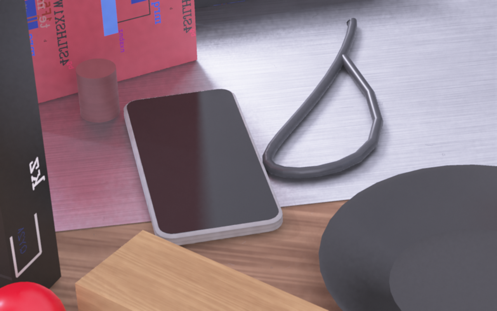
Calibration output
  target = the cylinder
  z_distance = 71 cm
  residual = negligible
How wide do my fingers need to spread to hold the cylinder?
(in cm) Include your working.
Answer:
Distance = 71.0 cm (from the question)
Edge pixels: (78, 92), (117, 88)
Apparent span = √((117 - 78)² + (92 - 88)²) = 39 px
Focal length ≈ 1350 px
Actual span = distance · apparent span / focal length = 71.0 · 39 / 1350 = 2.1 cm
